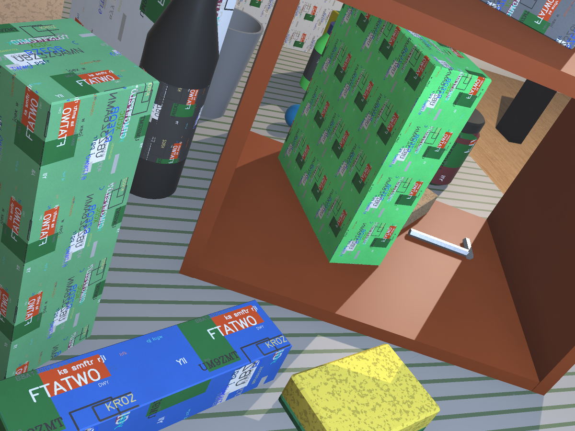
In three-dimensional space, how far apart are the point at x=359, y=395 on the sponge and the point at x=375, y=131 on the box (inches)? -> 8.4 inches
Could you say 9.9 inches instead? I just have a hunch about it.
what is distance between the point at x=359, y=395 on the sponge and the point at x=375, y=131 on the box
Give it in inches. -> 8.4 inches
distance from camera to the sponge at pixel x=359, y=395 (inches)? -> 16.9 inches
